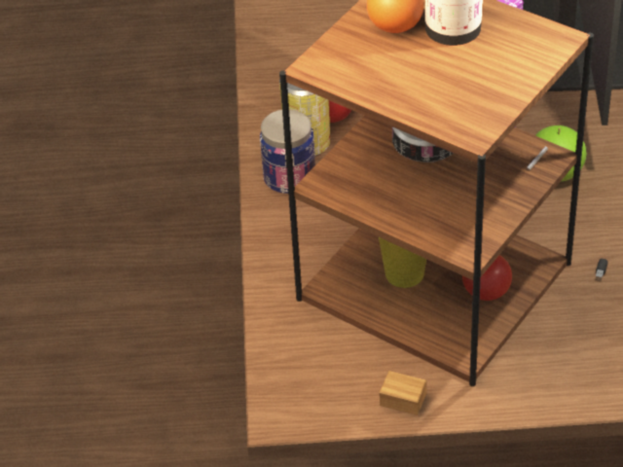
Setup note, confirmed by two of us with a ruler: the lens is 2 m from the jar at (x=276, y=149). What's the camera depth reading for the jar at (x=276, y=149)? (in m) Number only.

2

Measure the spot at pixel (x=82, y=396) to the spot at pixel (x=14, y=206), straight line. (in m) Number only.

0.45

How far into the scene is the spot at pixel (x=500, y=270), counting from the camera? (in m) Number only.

1.87

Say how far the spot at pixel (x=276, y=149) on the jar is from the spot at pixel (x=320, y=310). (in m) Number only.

0.21

